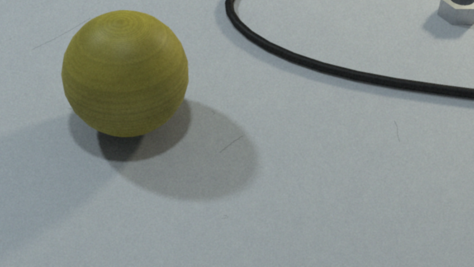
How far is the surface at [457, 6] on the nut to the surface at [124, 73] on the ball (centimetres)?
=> About 25.6 cm
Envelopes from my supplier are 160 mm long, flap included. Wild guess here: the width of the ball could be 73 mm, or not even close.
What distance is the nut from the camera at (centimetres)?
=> About 52.2 cm
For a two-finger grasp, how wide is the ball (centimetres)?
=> About 7.1 cm
